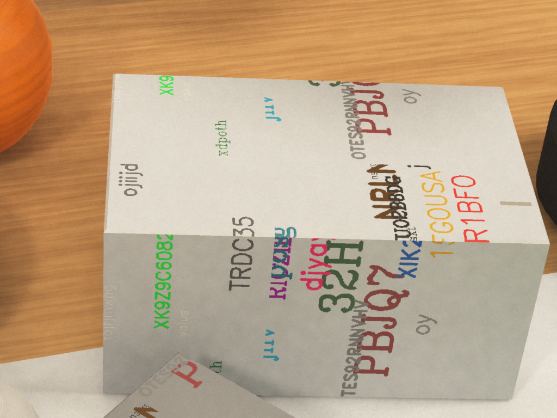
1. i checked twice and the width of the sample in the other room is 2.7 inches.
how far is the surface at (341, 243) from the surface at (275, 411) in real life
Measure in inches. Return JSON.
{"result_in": 2}
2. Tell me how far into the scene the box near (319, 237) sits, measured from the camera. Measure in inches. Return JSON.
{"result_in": 16.7}
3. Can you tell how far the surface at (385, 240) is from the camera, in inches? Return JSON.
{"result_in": 16.8}
